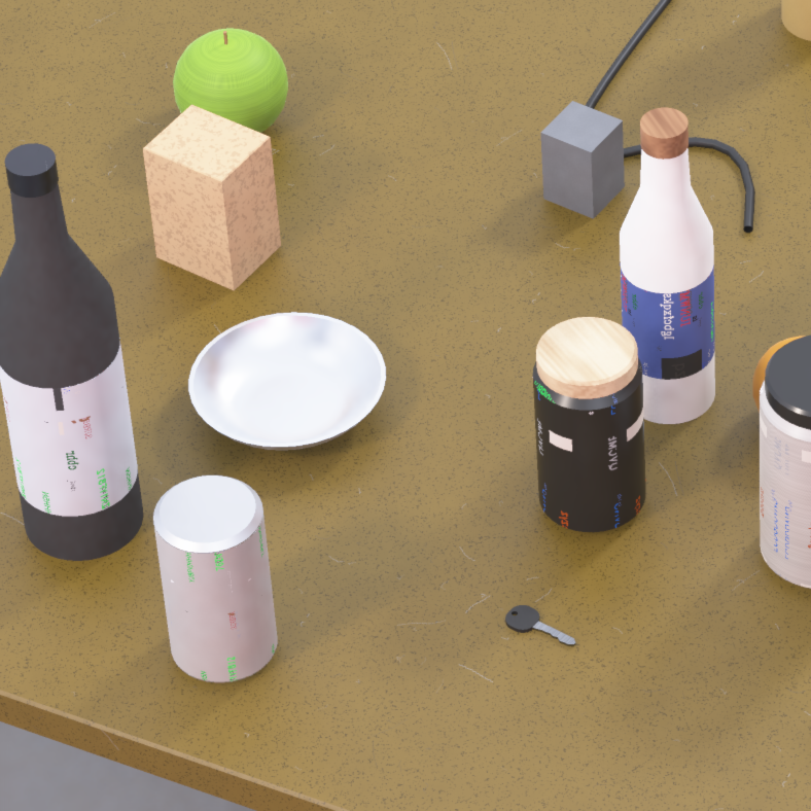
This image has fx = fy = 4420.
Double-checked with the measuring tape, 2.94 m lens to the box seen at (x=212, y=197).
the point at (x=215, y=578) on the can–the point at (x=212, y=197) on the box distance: 0.37 m
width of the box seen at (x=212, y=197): 0.08 m
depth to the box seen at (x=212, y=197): 2.94 m
